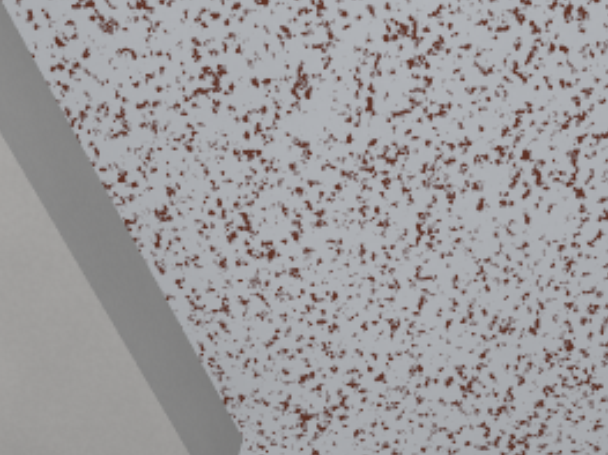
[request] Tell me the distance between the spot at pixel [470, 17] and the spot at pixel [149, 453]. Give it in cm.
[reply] about 8.1 centimeters
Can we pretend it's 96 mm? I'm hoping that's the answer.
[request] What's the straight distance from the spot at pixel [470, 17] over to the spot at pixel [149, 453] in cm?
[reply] about 8.1 centimeters
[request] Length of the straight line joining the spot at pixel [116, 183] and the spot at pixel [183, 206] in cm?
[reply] about 1.1 centimeters
